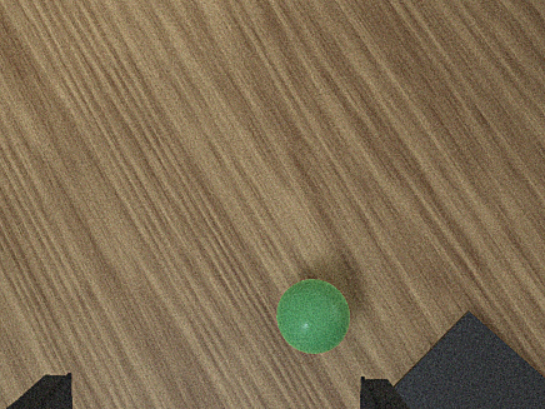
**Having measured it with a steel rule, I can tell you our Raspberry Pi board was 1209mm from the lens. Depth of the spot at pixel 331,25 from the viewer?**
351mm

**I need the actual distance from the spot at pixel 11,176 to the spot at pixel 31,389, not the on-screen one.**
289mm

